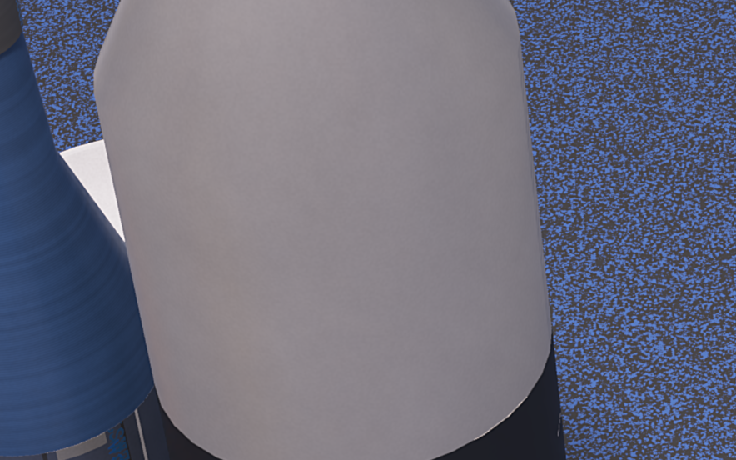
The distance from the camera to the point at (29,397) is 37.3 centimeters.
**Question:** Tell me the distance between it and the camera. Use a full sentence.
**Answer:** Relative to the camera, the point at (29,397) sits at a depth of 37.3 centimeters.

